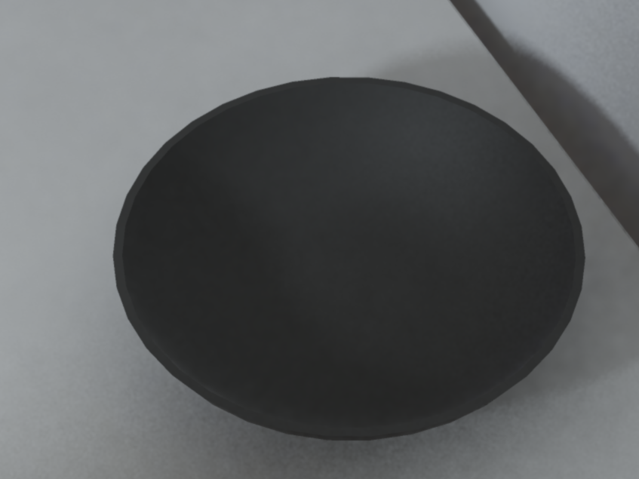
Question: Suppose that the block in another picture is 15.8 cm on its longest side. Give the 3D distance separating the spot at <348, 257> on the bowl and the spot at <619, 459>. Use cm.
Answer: 11.6 cm.

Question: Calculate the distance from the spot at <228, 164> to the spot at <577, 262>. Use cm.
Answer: 12.8 cm.

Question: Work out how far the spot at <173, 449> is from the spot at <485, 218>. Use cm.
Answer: 13.4 cm.

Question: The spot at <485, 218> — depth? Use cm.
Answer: 60 cm.

